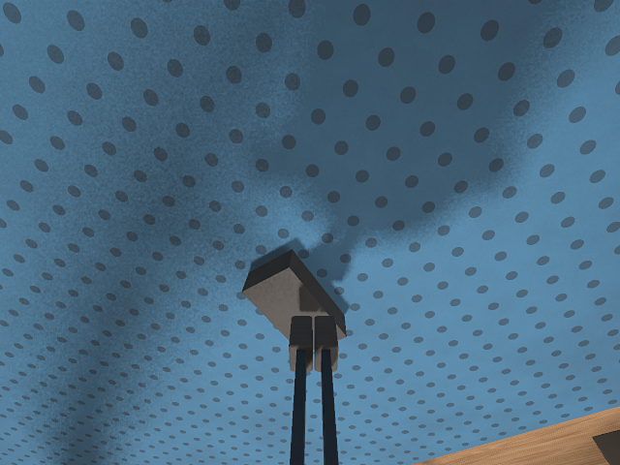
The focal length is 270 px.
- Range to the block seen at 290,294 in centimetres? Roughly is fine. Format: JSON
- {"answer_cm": 12}
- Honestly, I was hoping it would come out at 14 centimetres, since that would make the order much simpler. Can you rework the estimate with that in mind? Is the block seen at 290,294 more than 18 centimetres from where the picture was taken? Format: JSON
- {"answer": false}
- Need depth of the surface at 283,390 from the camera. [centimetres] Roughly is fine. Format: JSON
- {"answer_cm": 19}
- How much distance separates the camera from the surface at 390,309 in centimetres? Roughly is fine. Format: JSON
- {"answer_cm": 15}
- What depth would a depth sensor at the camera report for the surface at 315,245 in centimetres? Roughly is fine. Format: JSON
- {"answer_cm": 13}
